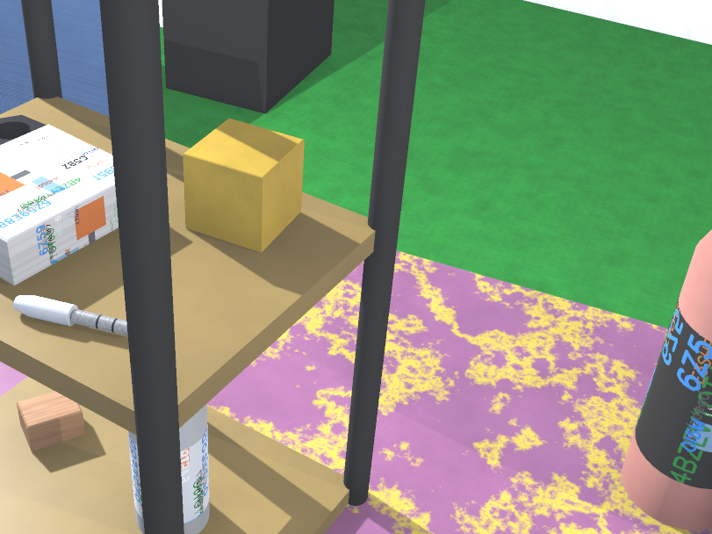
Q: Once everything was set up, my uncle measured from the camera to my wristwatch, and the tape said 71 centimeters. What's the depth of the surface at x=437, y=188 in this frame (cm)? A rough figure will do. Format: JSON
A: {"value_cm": 258}
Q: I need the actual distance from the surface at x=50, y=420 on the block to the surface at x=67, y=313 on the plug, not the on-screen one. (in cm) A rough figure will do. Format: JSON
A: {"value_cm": 23}
